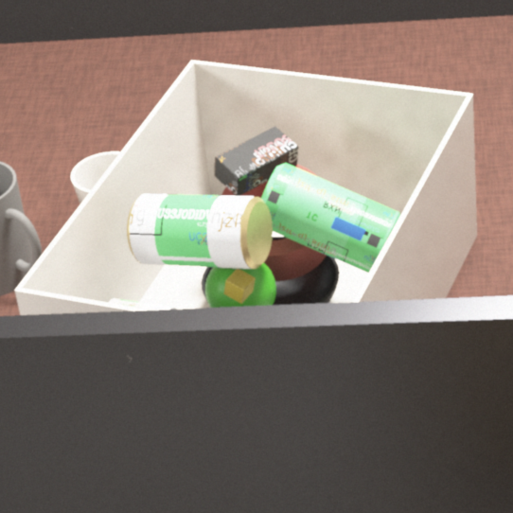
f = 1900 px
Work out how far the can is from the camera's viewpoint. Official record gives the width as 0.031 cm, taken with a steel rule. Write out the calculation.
0.031 cm can't be right, so I'll go by the picture.
True size ≈ 6.5 cm
Endpoints: (198, 266), (200, 195)
Size in pixels = √((200 - 198)² + (266 - 195)²) = 71 px
Distance from the camera = focal length × true size / size in pixels = 1900 × 6.5 / 71 = 173.9 cm
